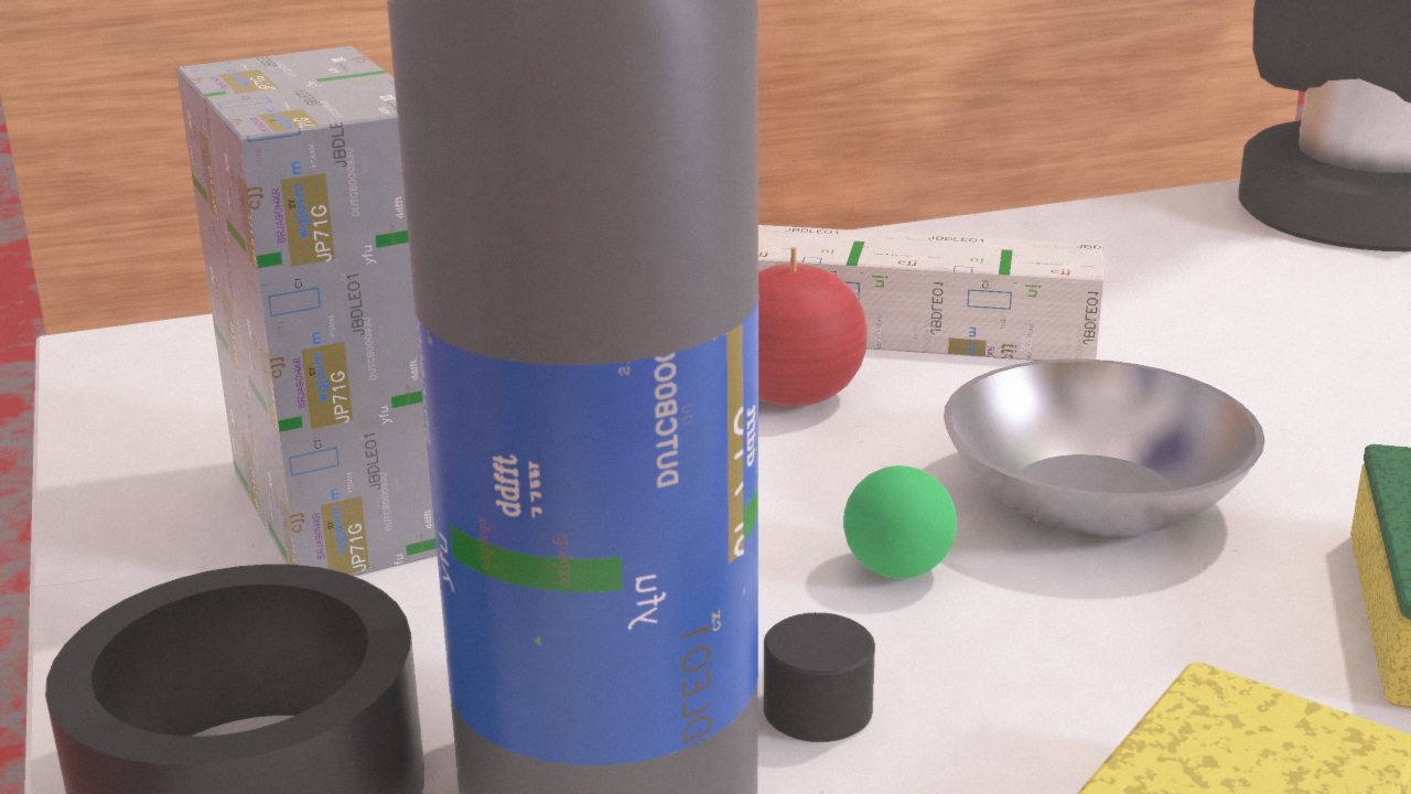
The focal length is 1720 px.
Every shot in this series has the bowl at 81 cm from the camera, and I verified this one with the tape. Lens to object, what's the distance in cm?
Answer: 81 cm.
